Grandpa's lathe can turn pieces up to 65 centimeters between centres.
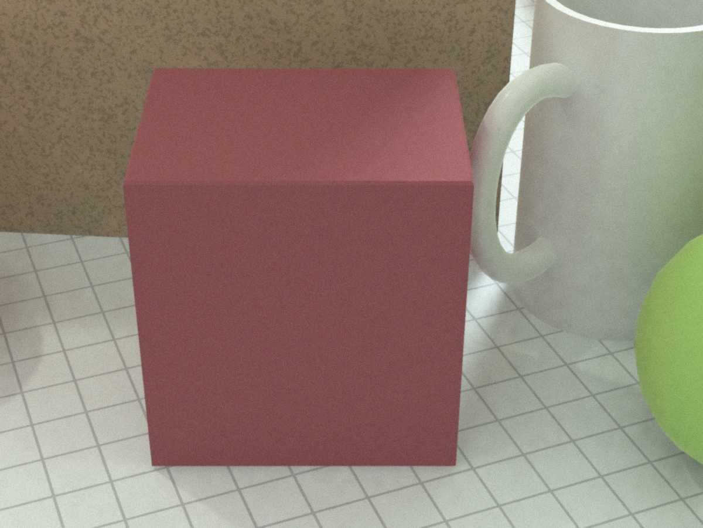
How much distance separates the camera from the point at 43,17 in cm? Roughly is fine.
45 centimeters
